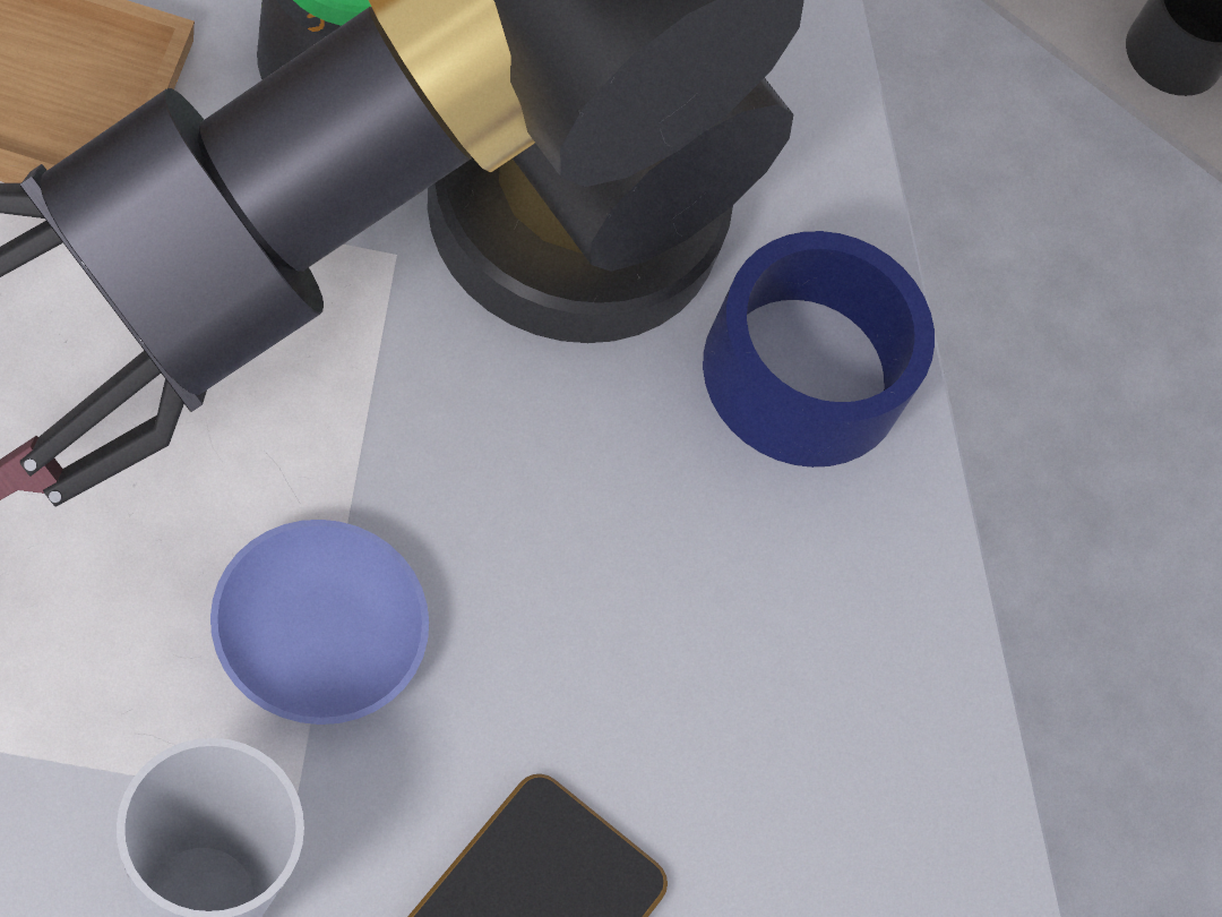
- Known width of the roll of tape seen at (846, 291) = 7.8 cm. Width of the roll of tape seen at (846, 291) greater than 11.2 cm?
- No
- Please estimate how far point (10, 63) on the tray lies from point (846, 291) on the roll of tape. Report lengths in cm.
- 33.6 cm
